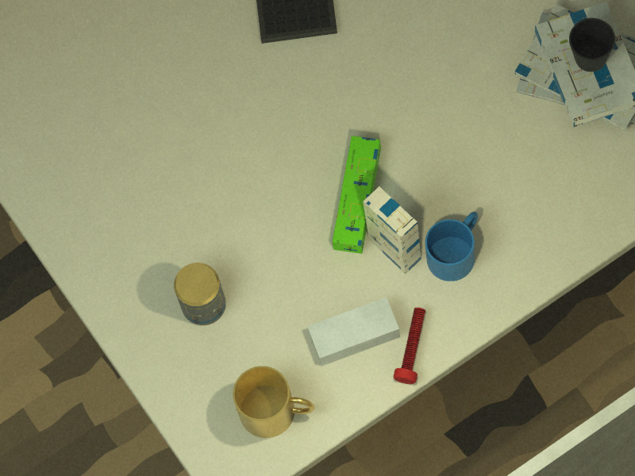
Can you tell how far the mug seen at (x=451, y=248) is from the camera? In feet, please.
14.3 ft

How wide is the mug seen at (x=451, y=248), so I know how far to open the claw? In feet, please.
0.3 ft

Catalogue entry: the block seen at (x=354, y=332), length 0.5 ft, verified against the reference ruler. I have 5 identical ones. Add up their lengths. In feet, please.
2.5 ft

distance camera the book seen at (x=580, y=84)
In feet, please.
15.8 ft

